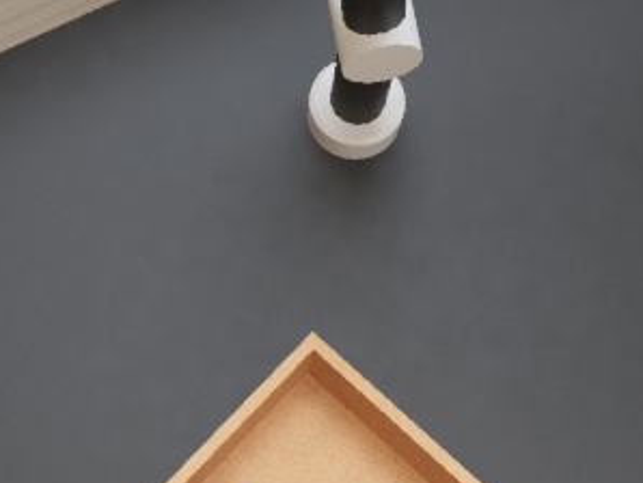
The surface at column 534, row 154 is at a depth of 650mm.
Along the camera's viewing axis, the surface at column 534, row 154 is 650mm out.
